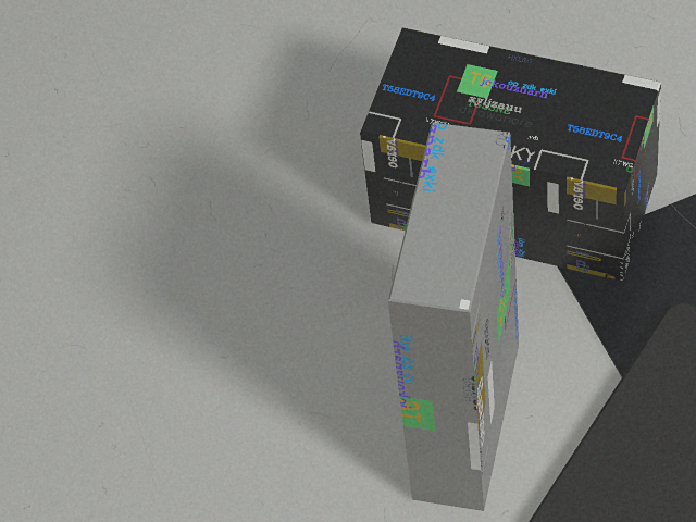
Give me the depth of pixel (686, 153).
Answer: around 122.6 cm
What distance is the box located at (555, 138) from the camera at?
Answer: around 114.2 cm
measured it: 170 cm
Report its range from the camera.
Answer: 170 cm
